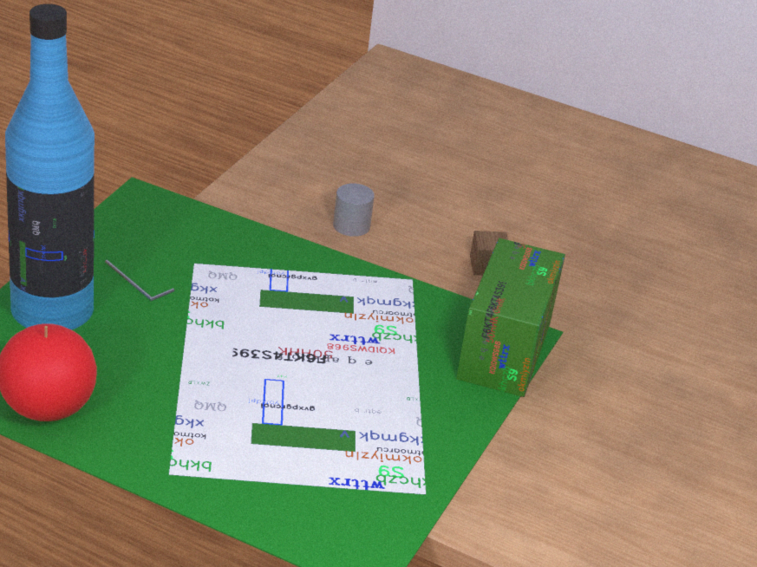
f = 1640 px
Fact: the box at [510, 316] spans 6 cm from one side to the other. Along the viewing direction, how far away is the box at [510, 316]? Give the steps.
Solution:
Real size ≈ 6.0 cm (given)
Edges: (470, 307), (548, 326)
Size in the image = sqrt((548 - 470)^2 + (326 - 307)^2) = 80 px
Distance from the camera = focal length * real size / size in the image = 1640 * 6.0 / 80 = 123.0 cm
